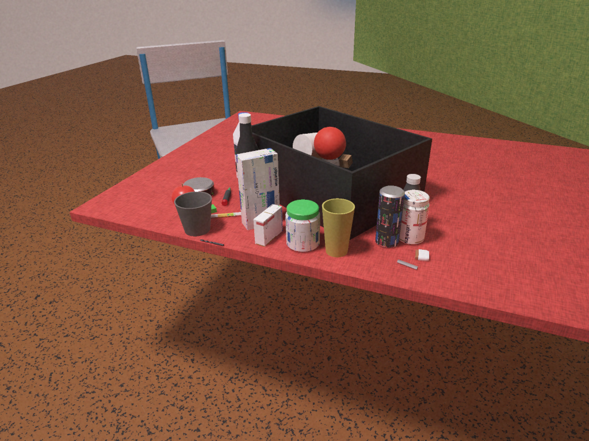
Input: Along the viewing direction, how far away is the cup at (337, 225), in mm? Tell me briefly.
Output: 932 millimeters from the camera.
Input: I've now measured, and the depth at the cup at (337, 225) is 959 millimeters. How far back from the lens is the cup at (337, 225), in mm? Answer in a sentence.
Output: It's 959 millimeters, as stated.
